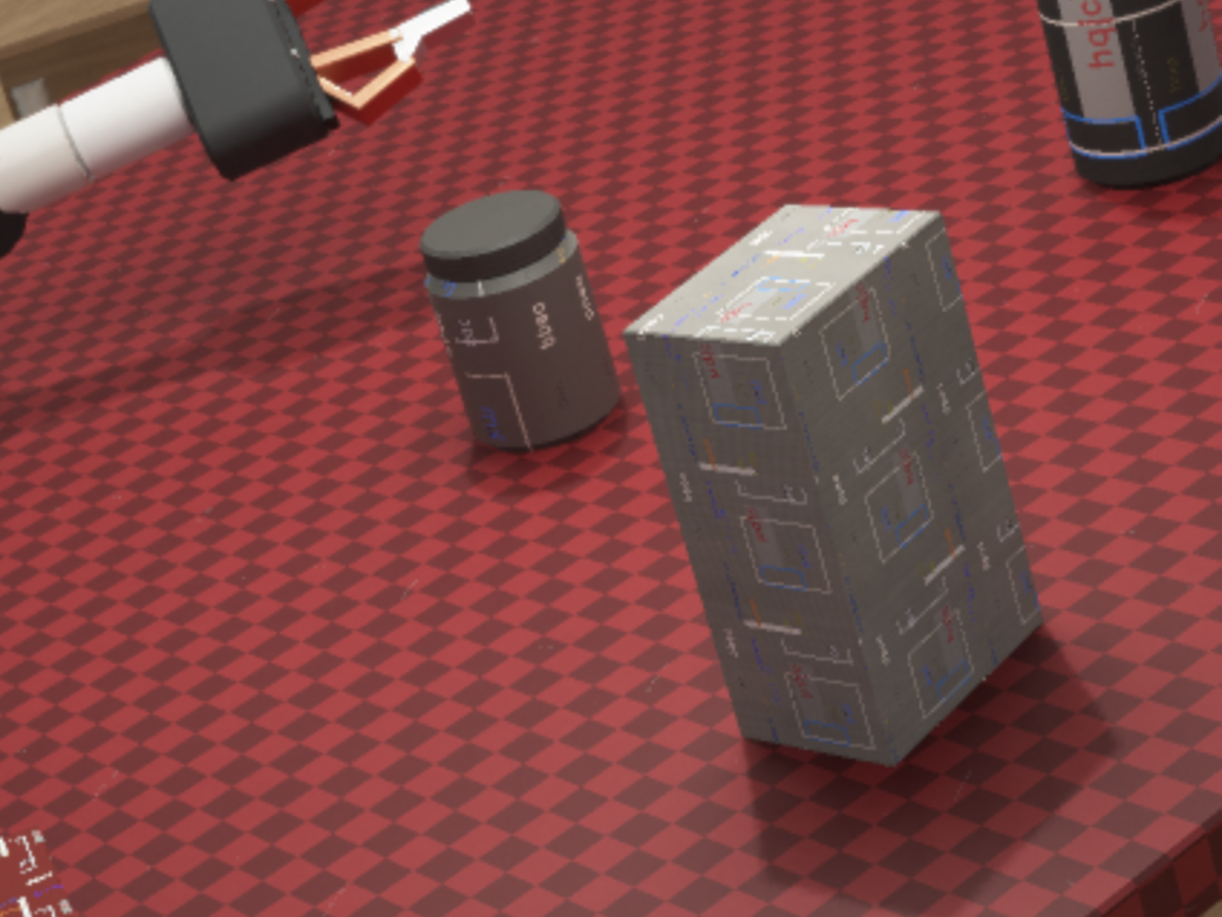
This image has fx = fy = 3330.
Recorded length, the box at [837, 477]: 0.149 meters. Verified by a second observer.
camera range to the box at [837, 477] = 0.858 meters
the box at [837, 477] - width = 0.091 meters
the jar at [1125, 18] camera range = 1.139 meters
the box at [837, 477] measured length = 0.149 meters
